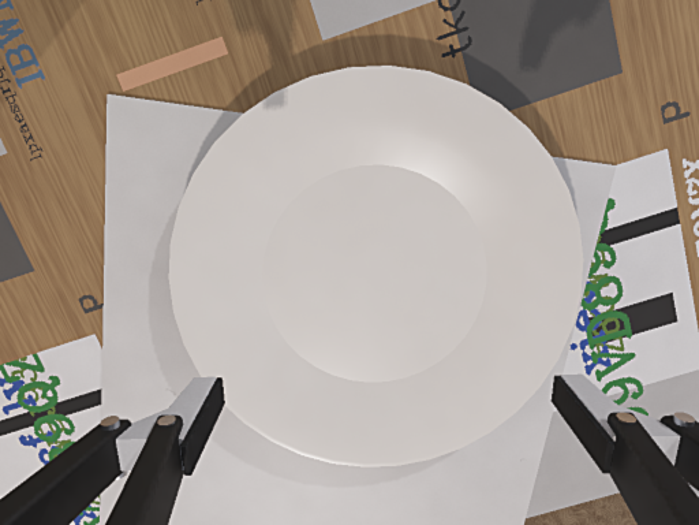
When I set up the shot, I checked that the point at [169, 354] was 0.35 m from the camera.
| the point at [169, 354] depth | 0.35 m |
